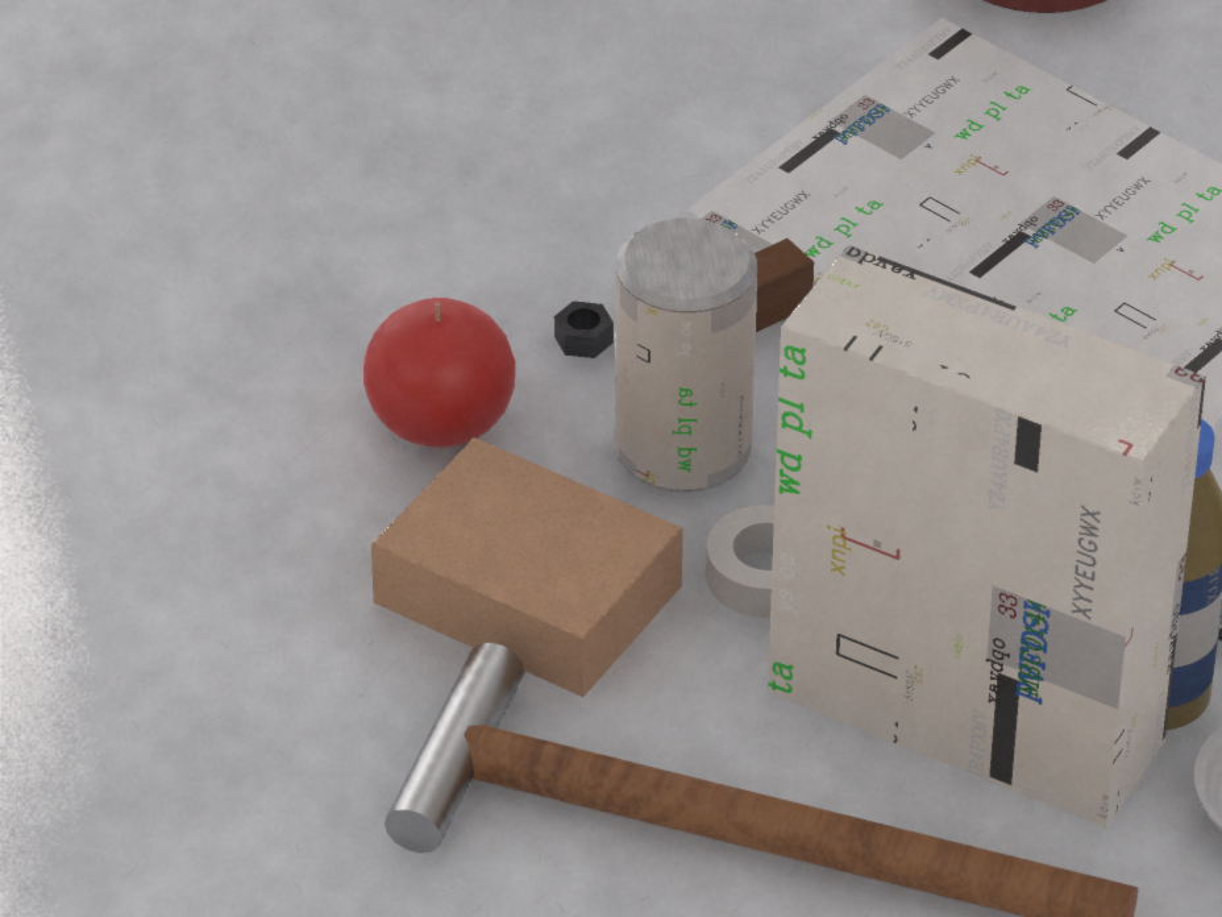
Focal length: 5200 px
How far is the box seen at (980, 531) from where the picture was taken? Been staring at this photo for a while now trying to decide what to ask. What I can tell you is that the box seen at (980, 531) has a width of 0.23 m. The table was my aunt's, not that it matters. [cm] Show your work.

Physical size ~ 23.0 cm (from the question)
Edges: (776, 462), (1179, 610)
Size in pixels = sqrt((1179 - 776)**2 + (610 - 462)**2) = 429 px
Depth = focal length * physical size / size in pixels = 5200 * 23.0 / 429 = 278.8 cm
